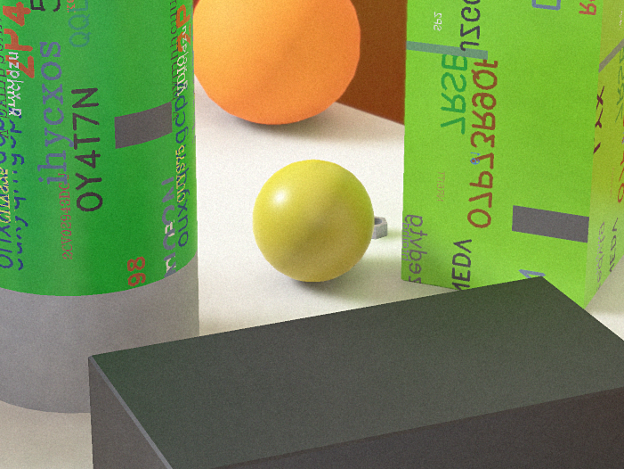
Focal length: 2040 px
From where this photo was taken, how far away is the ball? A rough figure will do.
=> The depth is 69 centimetres.
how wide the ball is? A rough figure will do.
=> It measures about 4 centimetres.
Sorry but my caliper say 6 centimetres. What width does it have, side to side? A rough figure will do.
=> 6 centimetres wide.
